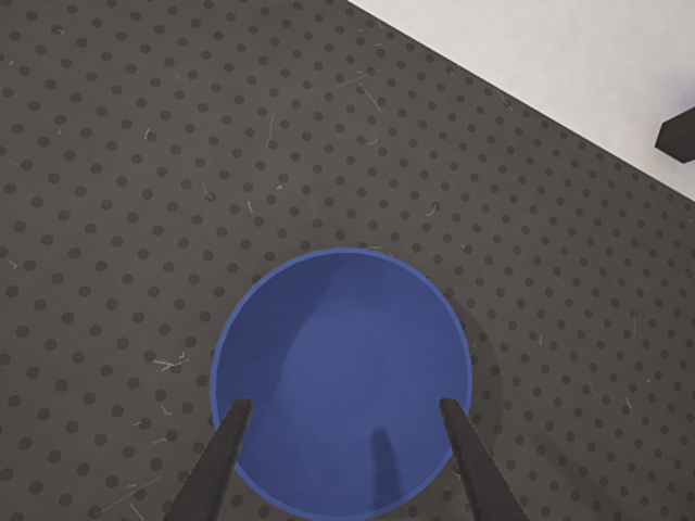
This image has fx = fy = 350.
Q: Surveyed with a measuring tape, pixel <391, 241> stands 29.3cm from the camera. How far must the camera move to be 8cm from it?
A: 21.3cm.
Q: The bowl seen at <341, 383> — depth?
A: 26.7cm.
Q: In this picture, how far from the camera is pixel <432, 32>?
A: 135.7cm.
